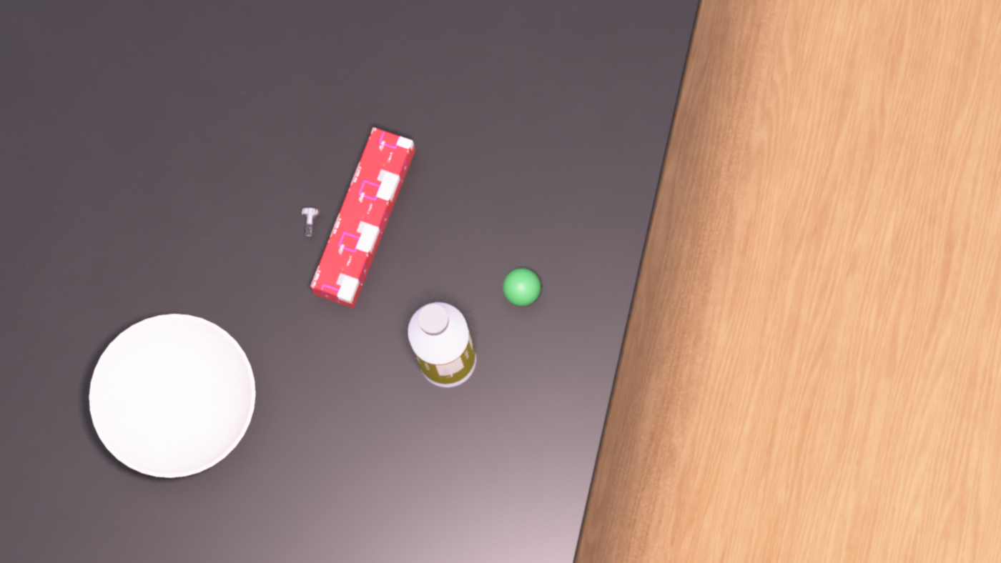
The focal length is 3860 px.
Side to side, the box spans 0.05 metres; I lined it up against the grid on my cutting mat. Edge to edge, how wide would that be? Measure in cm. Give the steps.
True size ≈ 5.0 cm (given)
Answer: 5.0 cm
